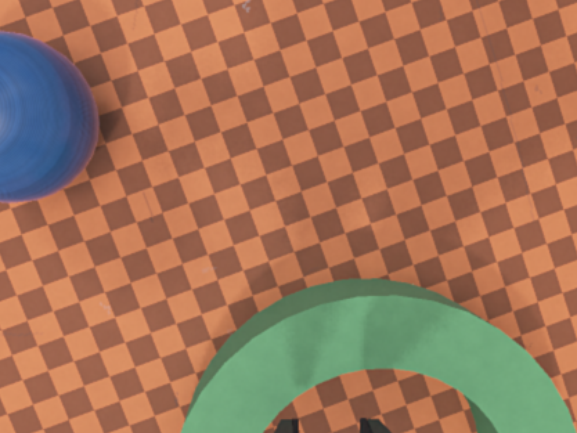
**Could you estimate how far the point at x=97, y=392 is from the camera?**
approximately 15.8 centimetres

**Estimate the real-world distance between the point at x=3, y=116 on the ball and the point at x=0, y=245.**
approximately 5.8 centimetres

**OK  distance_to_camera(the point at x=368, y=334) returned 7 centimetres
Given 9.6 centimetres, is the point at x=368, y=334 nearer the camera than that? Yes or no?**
yes

